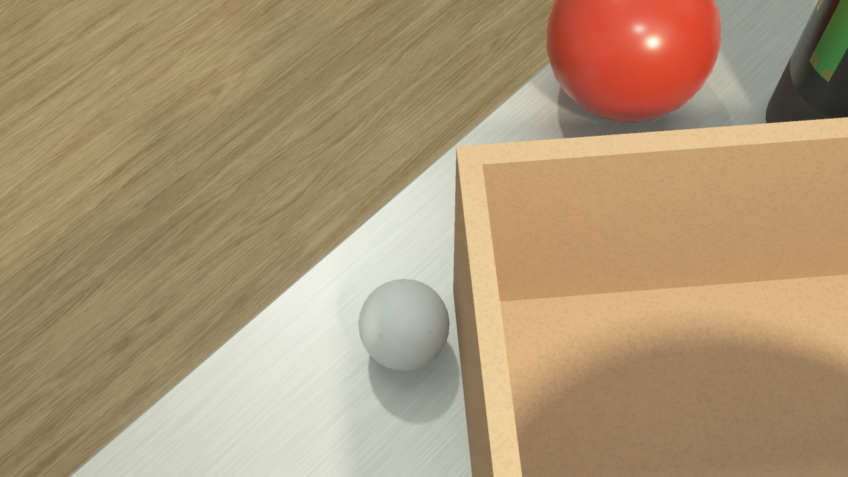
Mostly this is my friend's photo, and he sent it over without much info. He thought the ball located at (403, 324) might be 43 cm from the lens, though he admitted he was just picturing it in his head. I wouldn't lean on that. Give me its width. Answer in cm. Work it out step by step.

Distance: about 41.3 cm
Opposite edges: (358, 324), (448, 324)
Size in the image = 448 - 358 = 90 px
Focal length: about 970 px
Actual size = distance * size in the image / focal length = 41.3 * 90 / 970 = 3.8 cm
